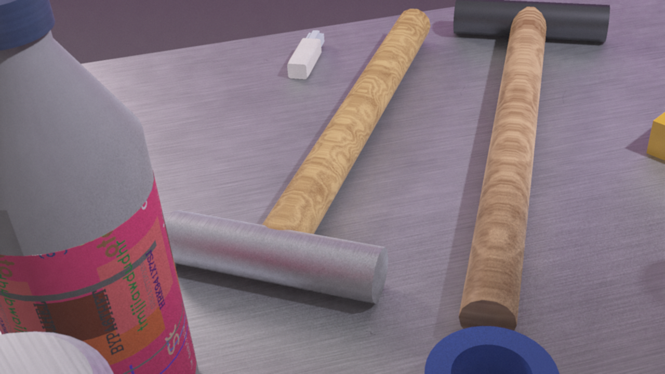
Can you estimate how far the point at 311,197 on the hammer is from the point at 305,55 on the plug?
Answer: ~18.6cm.
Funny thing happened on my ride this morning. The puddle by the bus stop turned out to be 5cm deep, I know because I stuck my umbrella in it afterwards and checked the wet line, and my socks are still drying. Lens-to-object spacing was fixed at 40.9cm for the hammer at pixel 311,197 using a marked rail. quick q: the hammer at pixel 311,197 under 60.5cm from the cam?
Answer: Yes.
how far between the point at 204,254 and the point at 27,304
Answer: ~13.2cm.
